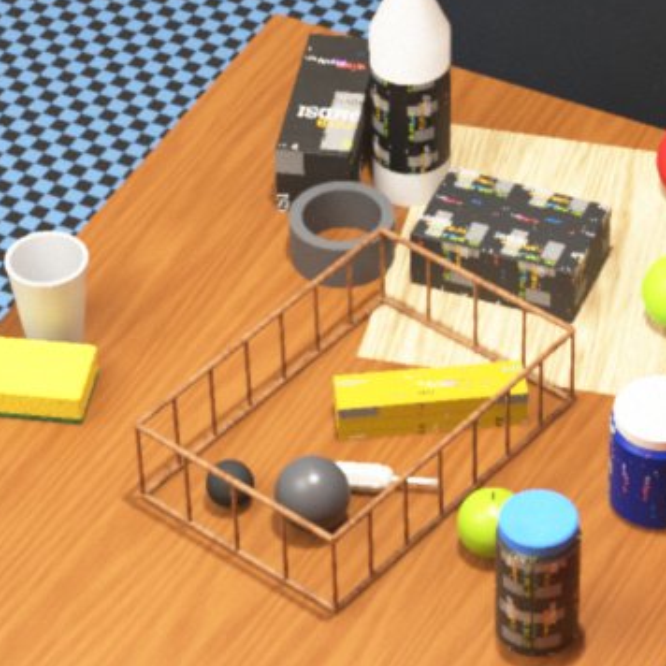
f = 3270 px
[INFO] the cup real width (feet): 0.2
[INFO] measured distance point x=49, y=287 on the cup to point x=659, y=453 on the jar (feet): 1.9
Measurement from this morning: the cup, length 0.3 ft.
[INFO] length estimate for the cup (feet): 0.3
